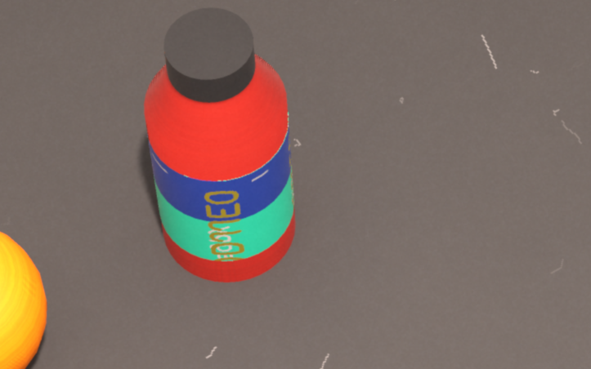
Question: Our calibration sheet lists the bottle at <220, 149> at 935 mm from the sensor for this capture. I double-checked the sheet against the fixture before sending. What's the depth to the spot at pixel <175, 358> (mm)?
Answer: 993 mm

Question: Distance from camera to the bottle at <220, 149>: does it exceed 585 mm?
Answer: Yes

